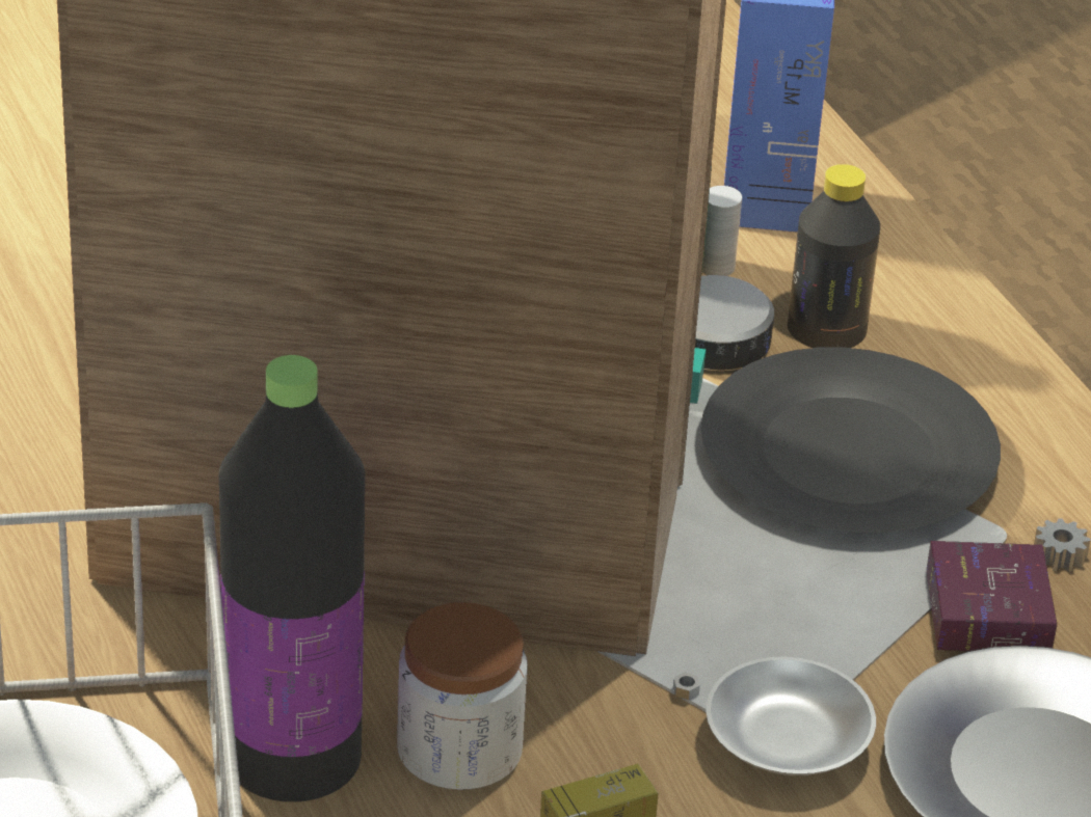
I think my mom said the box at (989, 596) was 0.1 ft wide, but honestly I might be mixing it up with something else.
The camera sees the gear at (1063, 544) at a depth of 7.4 ft.
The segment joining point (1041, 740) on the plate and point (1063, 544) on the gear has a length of 0.6 ft.
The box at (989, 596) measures 0.3 ft across.
